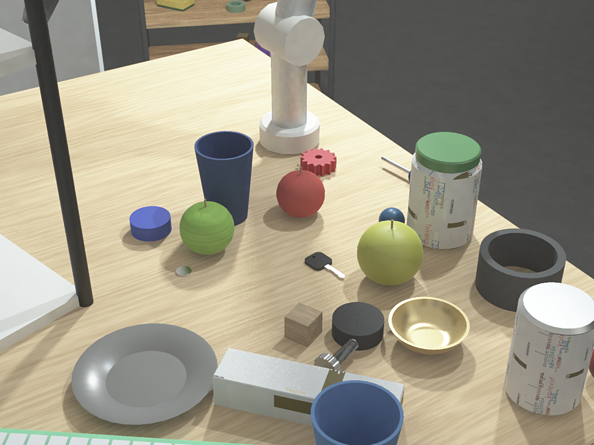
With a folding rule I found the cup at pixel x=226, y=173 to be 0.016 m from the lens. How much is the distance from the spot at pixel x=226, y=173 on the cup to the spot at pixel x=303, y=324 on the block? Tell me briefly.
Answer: Roughly 0.237 m.
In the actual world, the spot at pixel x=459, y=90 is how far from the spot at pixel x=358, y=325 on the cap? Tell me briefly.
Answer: The distance is about 2.308 m.
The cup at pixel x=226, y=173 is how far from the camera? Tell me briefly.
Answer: Roughly 1.066 m. The 0.016 m figure must have the wrong number or unit.
